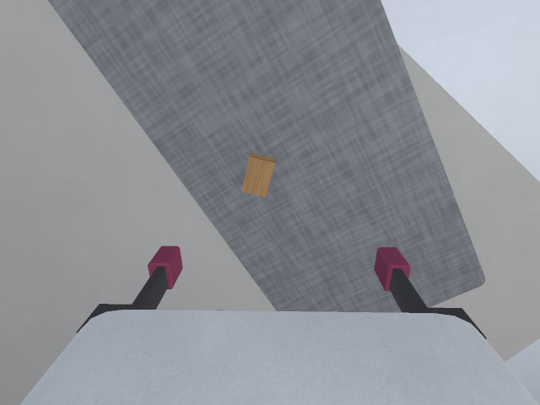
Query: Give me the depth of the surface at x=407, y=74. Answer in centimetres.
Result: 27.8 centimetres
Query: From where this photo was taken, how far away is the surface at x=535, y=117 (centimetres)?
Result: 102.5 centimetres
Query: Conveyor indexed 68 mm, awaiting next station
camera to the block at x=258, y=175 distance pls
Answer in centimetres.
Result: 29.6 centimetres
